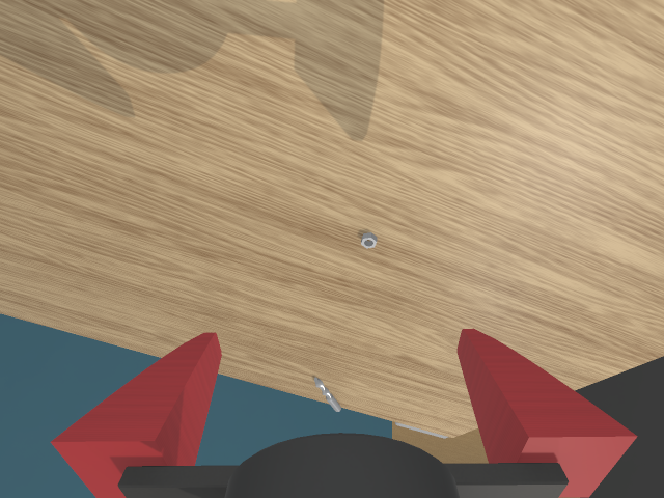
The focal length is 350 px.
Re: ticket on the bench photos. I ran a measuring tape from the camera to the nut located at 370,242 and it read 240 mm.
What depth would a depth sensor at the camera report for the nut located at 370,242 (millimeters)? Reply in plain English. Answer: It's 240 mm.
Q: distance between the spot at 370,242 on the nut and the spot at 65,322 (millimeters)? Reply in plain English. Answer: Straight line: 368 mm.
